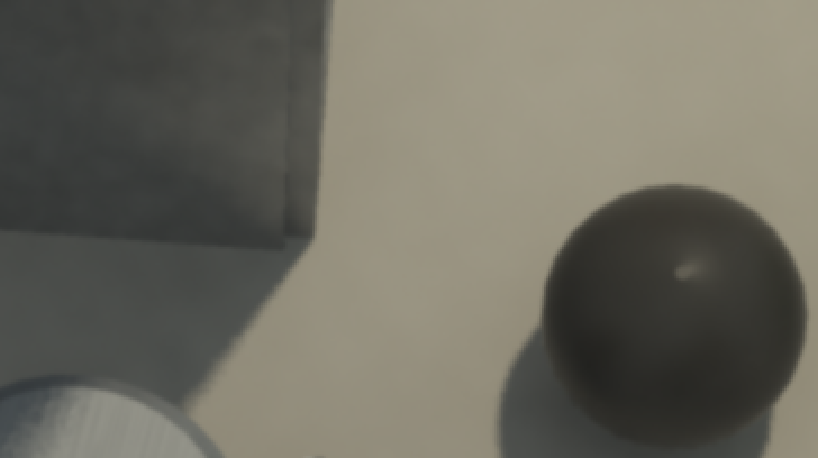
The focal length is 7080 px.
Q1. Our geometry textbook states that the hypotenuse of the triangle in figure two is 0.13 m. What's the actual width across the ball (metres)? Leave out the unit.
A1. 0.05

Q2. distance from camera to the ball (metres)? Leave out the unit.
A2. 1.48

